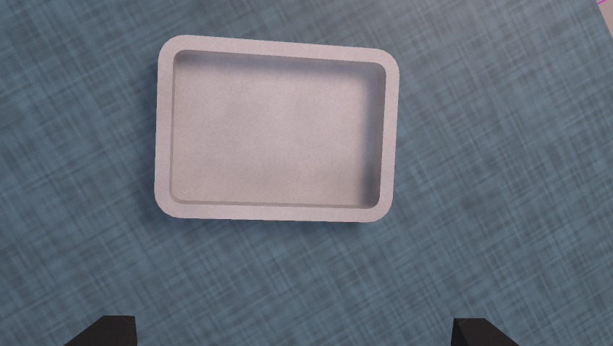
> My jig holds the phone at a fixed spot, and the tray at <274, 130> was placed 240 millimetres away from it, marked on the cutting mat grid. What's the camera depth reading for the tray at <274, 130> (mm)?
240 millimetres
